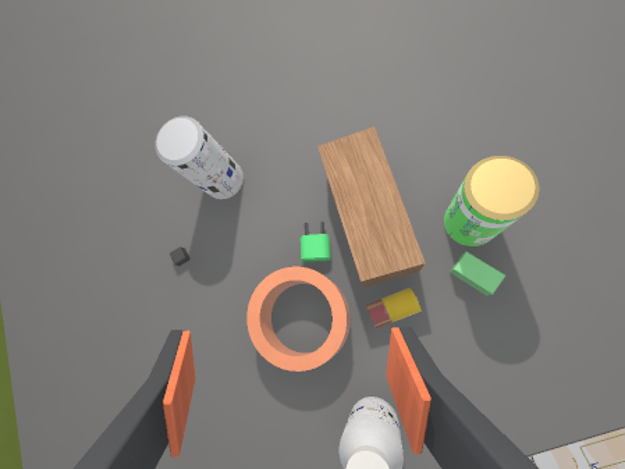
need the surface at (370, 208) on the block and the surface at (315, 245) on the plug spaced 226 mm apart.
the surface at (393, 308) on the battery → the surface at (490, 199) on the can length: 154 mm
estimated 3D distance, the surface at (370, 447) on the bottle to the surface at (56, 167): 554 mm
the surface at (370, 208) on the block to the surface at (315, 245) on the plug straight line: 87 mm
